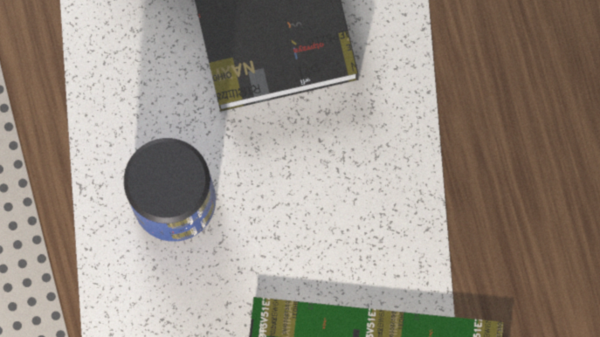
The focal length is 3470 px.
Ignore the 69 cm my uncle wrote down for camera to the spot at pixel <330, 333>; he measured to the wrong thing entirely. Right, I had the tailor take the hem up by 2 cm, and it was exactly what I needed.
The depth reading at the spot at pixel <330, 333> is 302 cm.
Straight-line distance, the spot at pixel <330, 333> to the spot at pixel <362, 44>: 26 cm.
